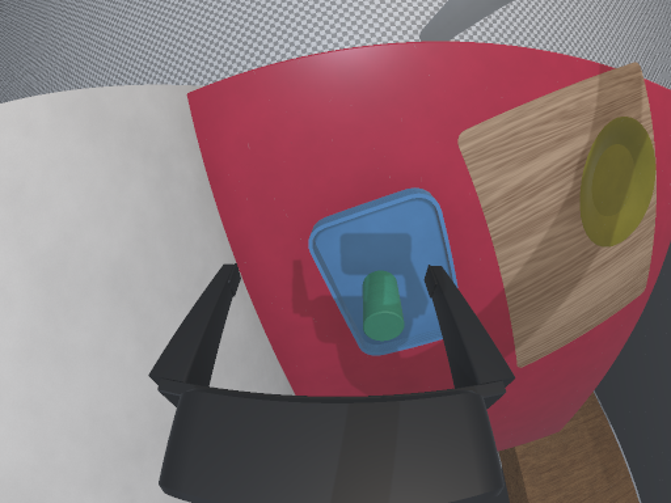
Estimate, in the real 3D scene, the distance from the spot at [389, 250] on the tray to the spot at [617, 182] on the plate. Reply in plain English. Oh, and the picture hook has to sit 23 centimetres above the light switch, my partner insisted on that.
It's about 34.8 centimetres.

